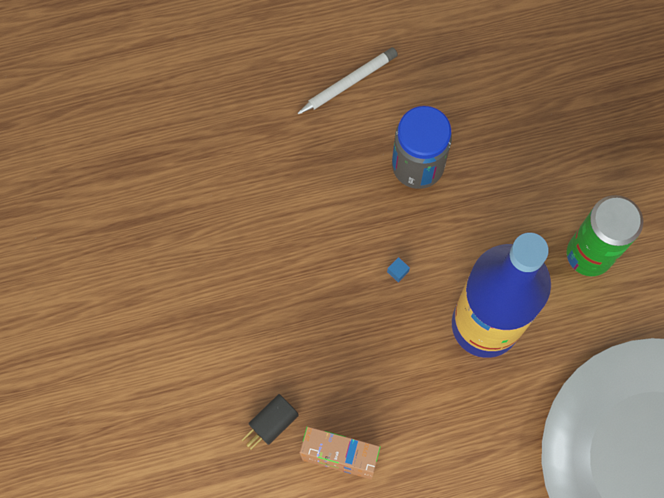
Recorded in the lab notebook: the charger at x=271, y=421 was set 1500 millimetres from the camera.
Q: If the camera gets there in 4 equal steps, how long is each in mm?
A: 375
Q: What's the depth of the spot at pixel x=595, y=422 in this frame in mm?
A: 1527
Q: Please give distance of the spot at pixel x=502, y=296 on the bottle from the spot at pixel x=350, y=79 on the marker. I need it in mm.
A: 505
